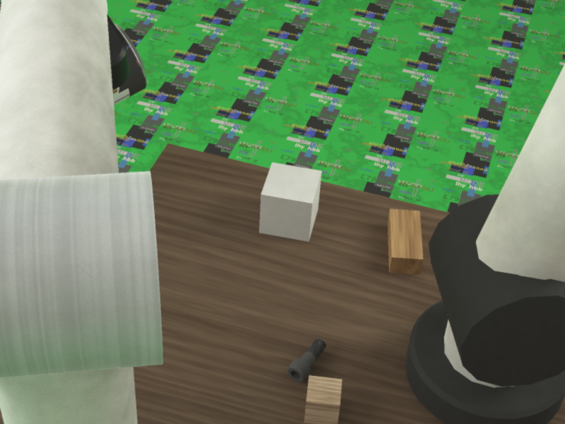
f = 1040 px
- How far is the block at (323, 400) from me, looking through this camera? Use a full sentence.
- The distance between the lens and the block at (323, 400) is 867 millimetres.
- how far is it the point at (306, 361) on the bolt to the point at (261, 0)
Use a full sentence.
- In the real scene, the point at (306, 361) on the bolt and the point at (261, 0) are separated by 2319 millimetres, point to point.
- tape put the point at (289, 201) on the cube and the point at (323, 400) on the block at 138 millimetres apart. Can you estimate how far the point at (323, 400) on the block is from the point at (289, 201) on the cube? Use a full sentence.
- The segment joining the point at (289, 201) on the cube and the point at (323, 400) on the block has a length of 138 millimetres.
